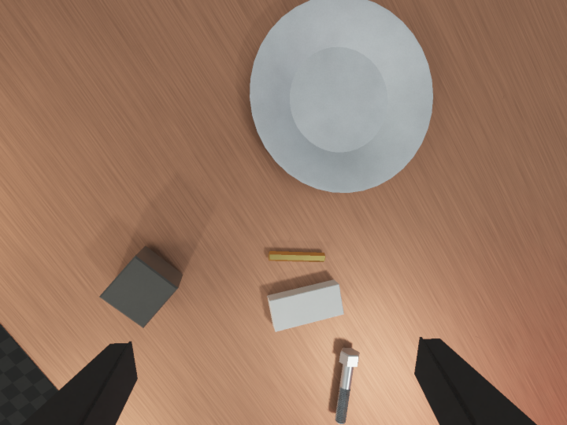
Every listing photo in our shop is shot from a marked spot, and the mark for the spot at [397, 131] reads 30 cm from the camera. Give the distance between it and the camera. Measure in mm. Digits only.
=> 300
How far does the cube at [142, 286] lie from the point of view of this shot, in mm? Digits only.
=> 249
